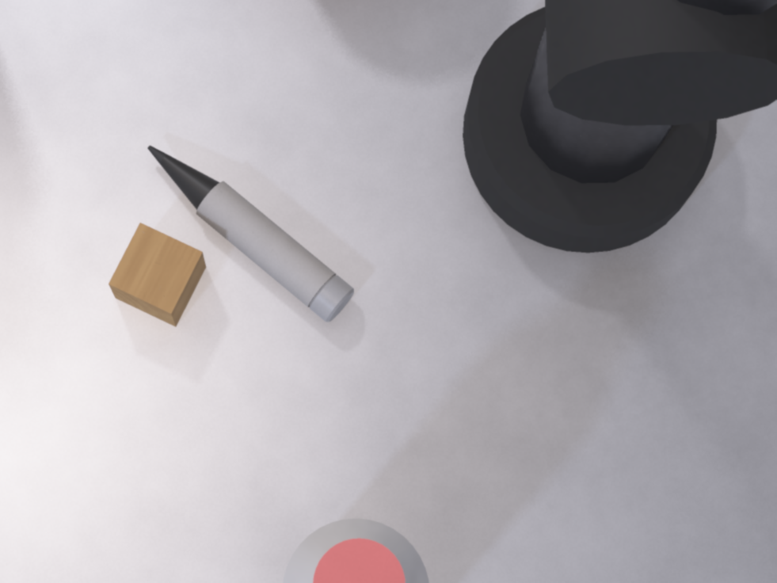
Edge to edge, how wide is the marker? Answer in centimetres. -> about 1.8 centimeters
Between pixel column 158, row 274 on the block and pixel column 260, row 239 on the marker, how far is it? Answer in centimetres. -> about 4.5 centimeters
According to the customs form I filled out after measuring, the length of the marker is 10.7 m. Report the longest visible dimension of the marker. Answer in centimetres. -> Roughly 10.7 centimeters. The 10.7 m figure must have the wrong number or unit.
